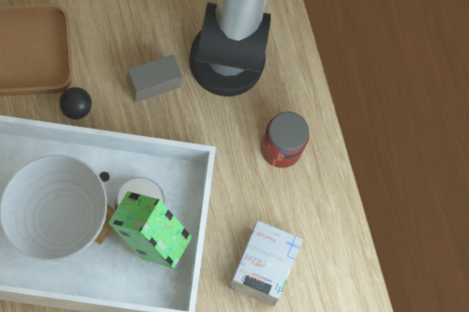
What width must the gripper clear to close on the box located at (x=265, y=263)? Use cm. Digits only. 8
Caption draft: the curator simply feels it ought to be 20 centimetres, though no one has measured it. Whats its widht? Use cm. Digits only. 8
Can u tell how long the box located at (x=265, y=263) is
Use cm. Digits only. 12
